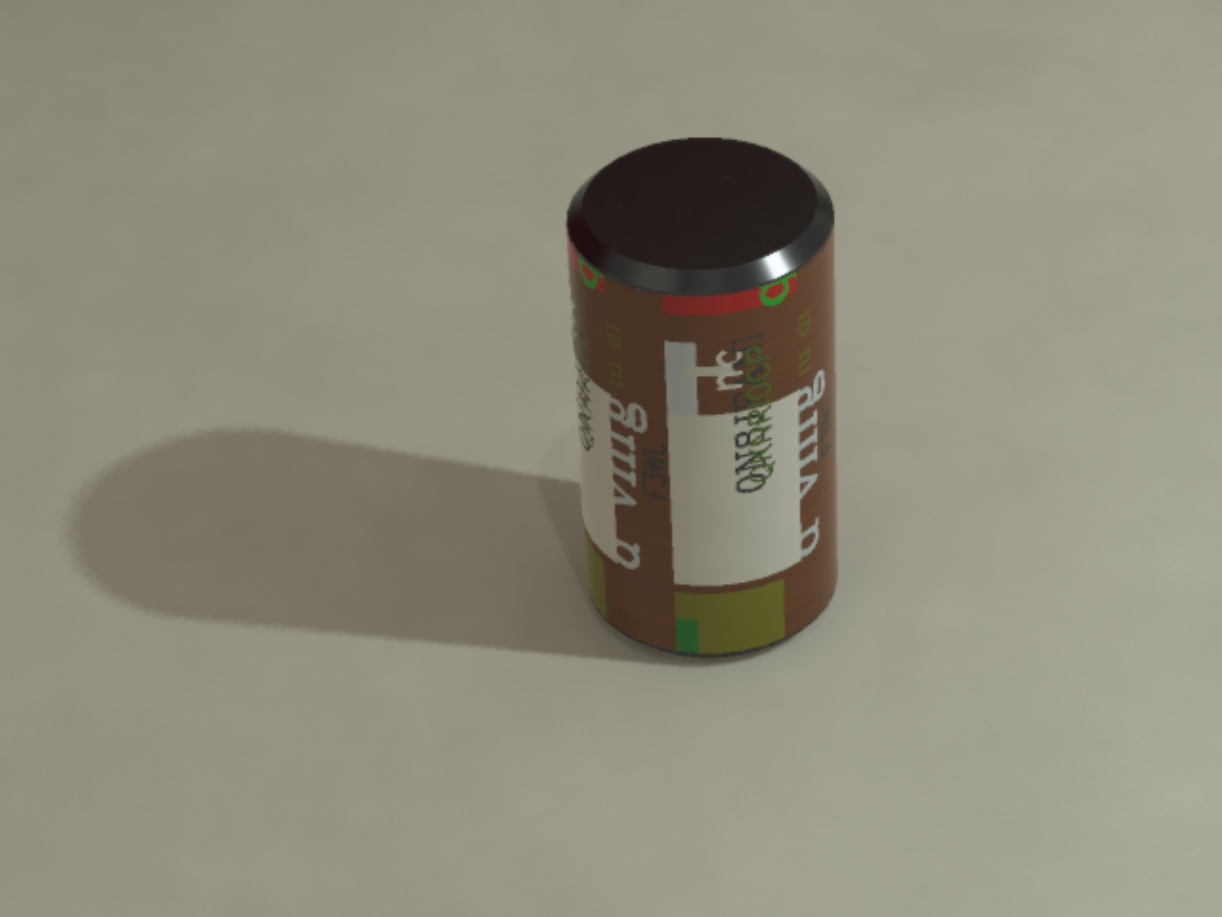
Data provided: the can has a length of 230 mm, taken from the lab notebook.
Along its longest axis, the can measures 230 mm.
